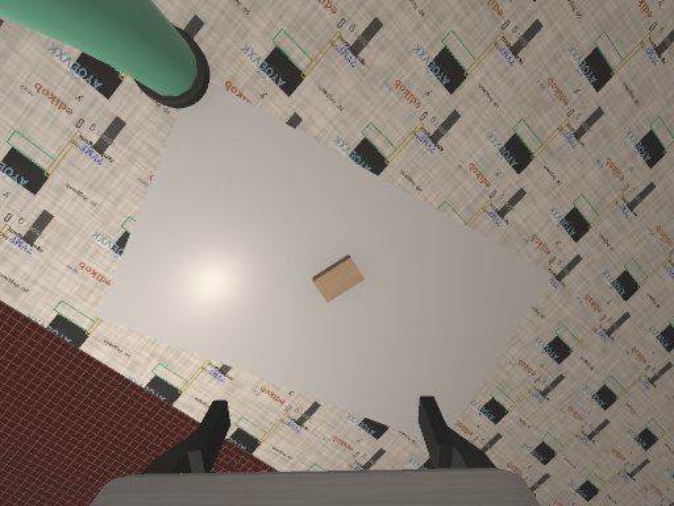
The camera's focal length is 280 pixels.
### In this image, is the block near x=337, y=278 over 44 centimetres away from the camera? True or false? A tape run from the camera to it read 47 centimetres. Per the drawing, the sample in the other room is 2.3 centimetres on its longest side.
true

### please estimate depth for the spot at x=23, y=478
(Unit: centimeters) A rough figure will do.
160

